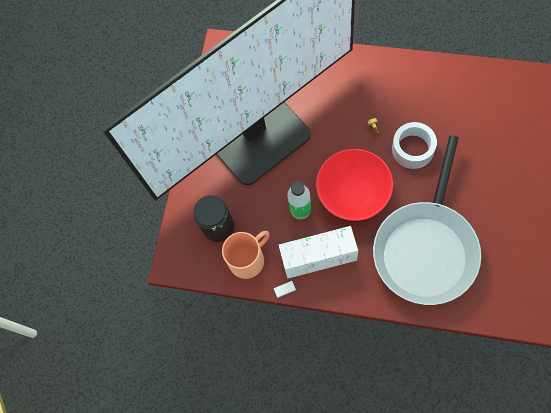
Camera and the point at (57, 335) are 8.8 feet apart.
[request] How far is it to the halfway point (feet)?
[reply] 4.4 feet.
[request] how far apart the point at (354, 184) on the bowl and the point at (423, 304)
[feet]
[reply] 1.3 feet.
